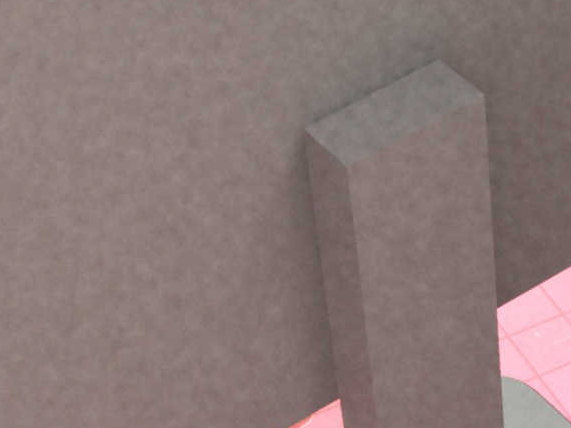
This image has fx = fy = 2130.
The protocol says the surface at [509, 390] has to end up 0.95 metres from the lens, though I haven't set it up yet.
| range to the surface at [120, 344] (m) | 0.702 |
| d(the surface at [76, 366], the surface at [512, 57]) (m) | 0.184 |
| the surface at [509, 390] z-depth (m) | 0.965 |
